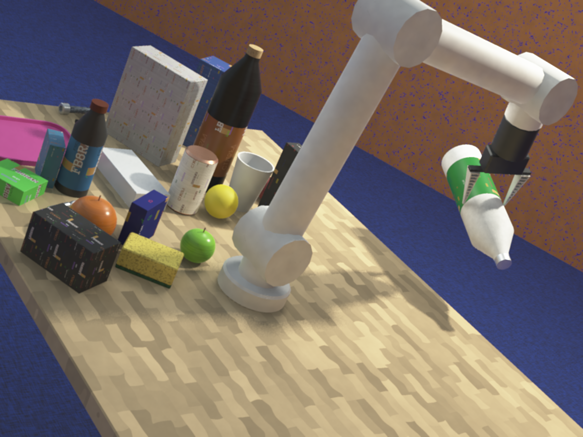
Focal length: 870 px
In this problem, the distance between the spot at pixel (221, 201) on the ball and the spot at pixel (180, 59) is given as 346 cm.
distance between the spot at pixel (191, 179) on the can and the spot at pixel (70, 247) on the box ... 38 cm.
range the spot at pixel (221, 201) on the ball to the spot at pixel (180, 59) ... 346 cm.
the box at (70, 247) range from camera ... 129 cm.
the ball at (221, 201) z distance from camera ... 167 cm.
